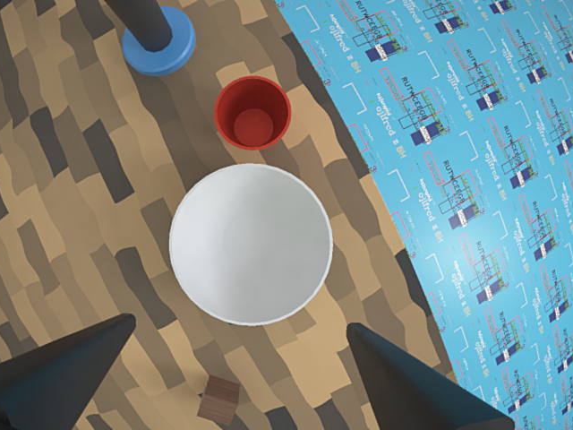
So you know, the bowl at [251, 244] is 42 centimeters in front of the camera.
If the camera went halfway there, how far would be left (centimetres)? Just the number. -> 21
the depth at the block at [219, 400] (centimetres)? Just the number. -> 38.1
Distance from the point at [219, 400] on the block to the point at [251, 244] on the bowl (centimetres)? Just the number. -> 19
